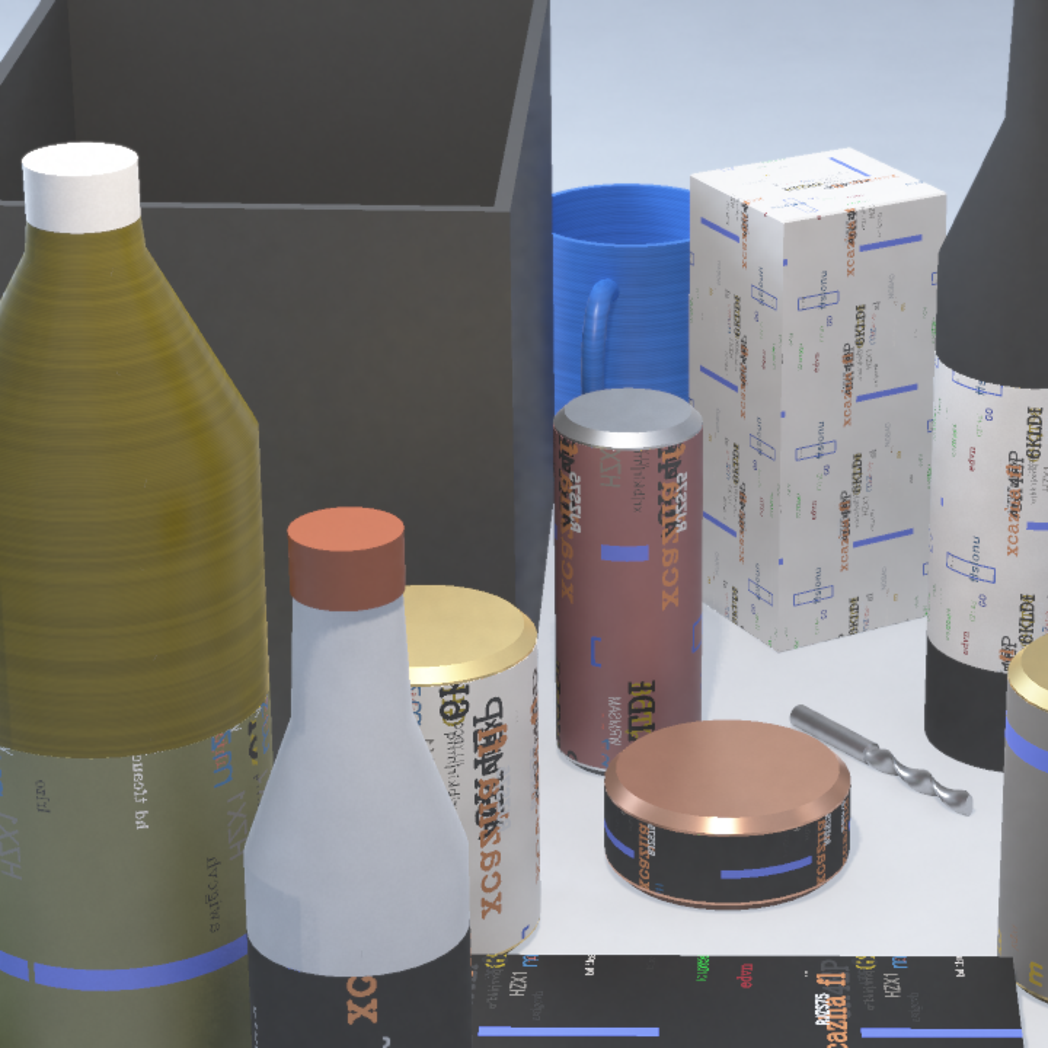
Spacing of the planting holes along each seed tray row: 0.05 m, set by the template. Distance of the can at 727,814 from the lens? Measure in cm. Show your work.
Real size ≈ 8.3 cm
Edge pixels: (604, 814), (849, 814)
Size in the image = 849 - 604 = 245 px
Focal length ≈ 3820 px
Distance from the camera = focal length * real size / size in the image = 3820 * 8.3 / 245 = 129.4 cm
